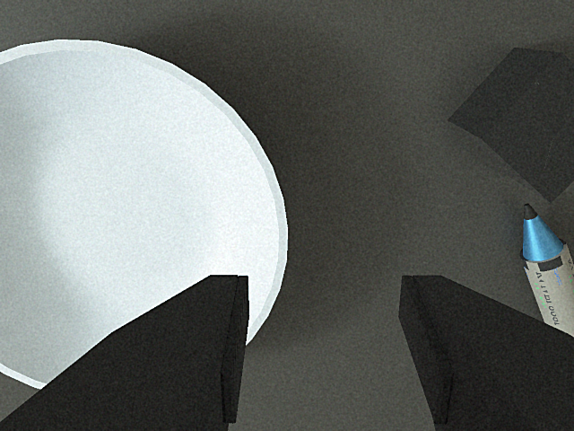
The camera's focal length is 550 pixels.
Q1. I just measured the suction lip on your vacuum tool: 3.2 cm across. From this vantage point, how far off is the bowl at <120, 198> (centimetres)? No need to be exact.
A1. 20

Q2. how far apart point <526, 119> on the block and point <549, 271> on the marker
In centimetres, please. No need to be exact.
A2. 7

